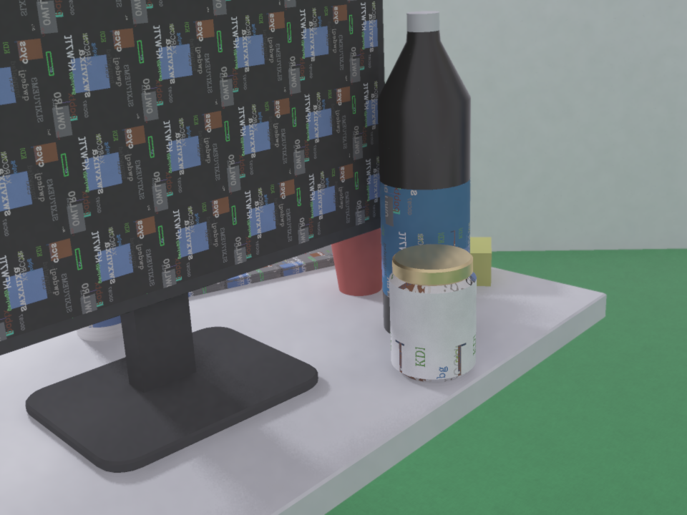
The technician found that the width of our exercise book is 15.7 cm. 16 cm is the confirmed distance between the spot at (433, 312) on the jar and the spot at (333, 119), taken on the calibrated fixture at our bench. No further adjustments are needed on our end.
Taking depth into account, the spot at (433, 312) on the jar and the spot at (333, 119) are 16 cm apart.
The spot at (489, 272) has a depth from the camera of 76.5 cm.
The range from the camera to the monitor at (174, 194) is 56.9 cm.
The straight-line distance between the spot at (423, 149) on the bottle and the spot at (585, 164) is 225.7 cm.
